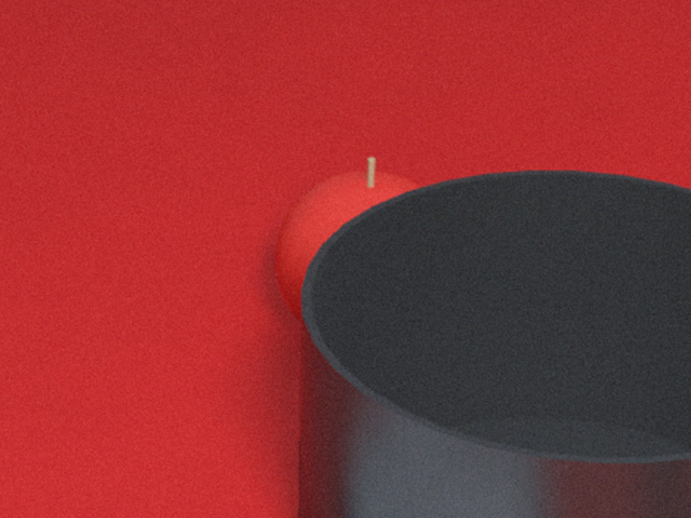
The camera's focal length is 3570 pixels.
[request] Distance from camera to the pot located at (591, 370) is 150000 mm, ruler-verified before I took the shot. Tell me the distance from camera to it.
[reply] That 150000 mm doesn't fit this picture. I'd estimate 1178 mm.
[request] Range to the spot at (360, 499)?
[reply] 1046 mm.
